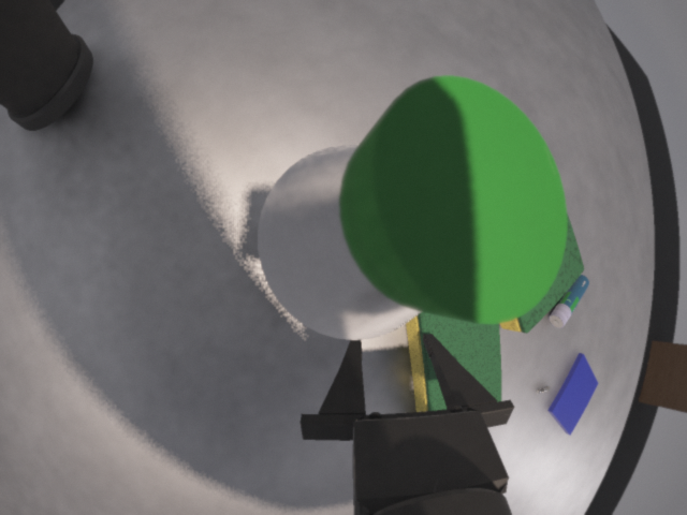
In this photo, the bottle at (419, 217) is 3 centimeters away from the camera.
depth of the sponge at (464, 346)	20 centimeters.
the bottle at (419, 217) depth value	3 centimeters.
